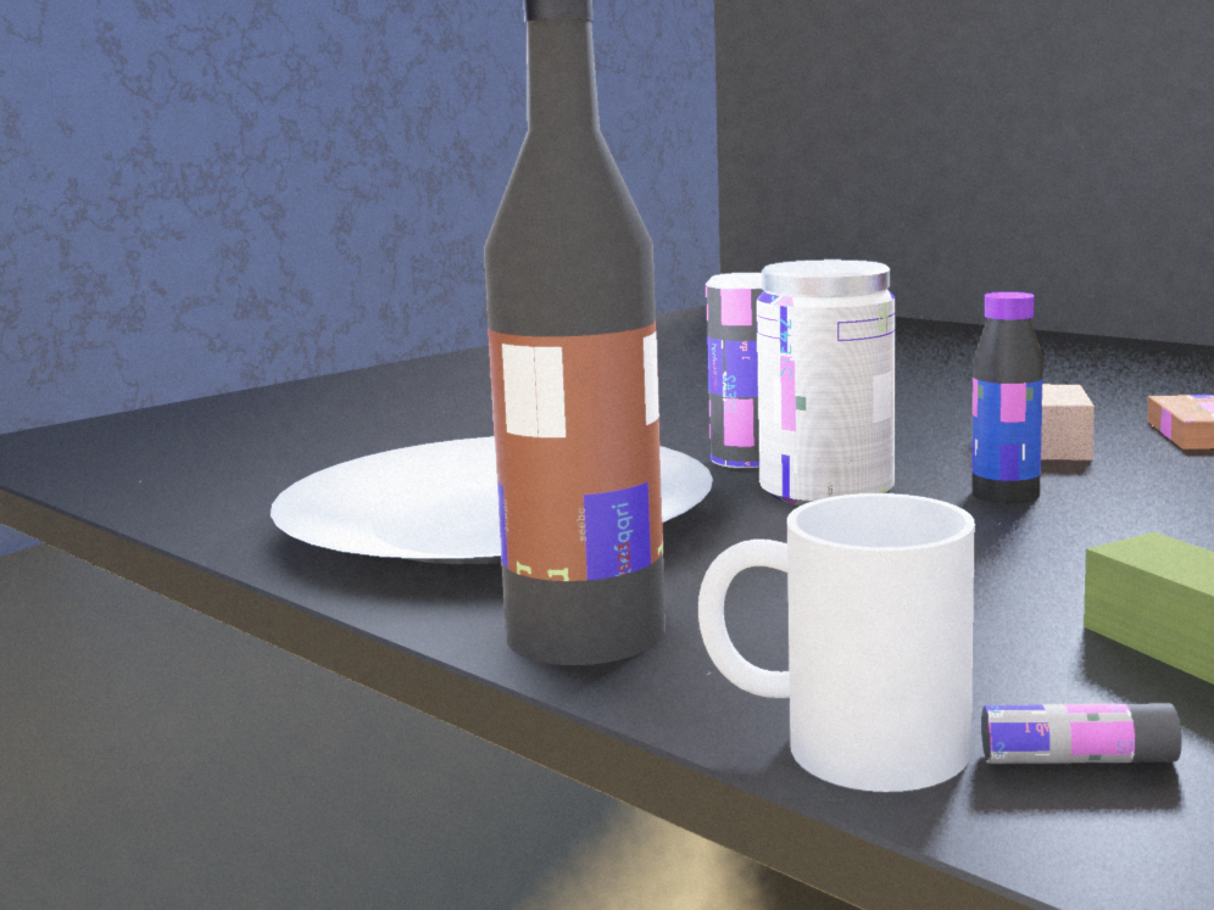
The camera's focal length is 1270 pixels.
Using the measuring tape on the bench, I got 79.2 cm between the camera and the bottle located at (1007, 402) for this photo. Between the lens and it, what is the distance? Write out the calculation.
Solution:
Depth ≈ 79.2 cm (your figure)
There's nothing to calculate: the depth is 79.2 cm.
